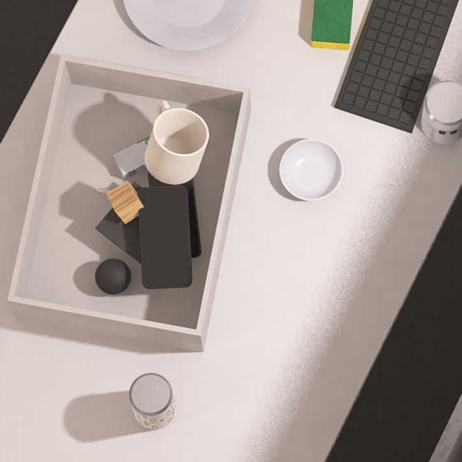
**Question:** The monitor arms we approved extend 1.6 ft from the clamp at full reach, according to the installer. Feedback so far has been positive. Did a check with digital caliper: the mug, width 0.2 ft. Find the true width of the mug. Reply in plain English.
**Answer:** 0.2 ft

